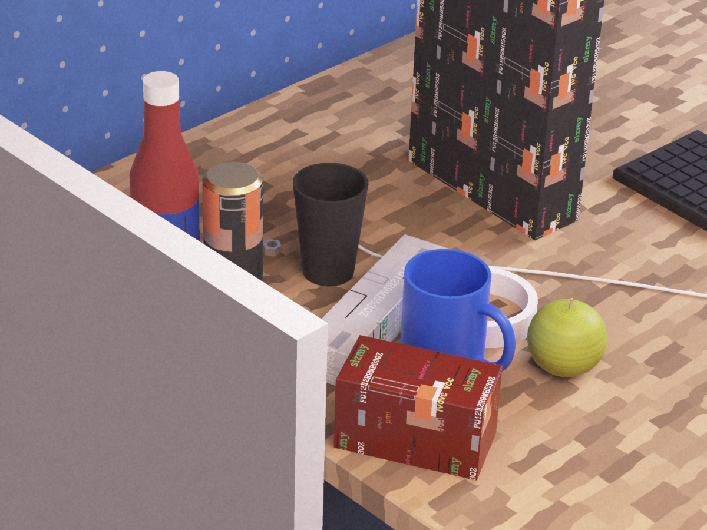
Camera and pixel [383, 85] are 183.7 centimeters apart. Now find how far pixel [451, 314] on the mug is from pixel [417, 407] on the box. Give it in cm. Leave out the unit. 9.6
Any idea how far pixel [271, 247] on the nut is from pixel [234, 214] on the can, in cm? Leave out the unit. 13.1
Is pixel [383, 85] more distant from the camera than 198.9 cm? No
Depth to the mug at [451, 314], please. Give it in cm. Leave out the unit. 139.4
